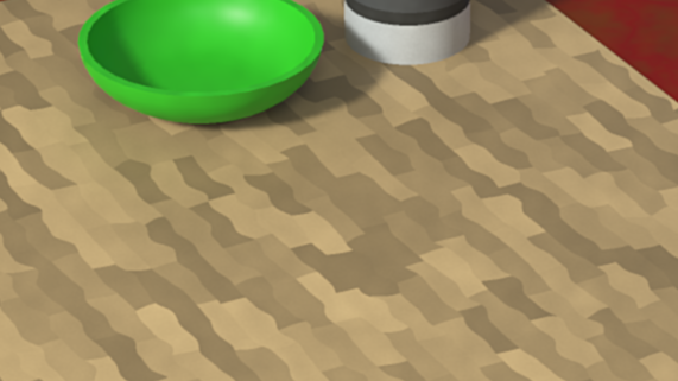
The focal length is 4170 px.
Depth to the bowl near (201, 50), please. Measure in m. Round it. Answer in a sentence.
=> The z-distance from the camera to the bowl near (201, 50) is 1.4 metres.
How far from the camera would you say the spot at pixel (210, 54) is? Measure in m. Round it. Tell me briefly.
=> The spot at pixel (210, 54) sits 1.4 metres from the camera.
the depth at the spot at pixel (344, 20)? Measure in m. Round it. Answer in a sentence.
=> The spot at pixel (344, 20) has a depth from the camera of 1.5 metres.
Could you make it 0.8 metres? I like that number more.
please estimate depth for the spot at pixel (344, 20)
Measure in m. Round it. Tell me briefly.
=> The depth of the spot at pixel (344, 20) is 1.5 metres.
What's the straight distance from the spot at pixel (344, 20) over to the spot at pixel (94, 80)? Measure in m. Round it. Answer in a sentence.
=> A straight line from the spot at pixel (344, 20) to the spot at pixel (94, 80) would be 0.1 metres long.
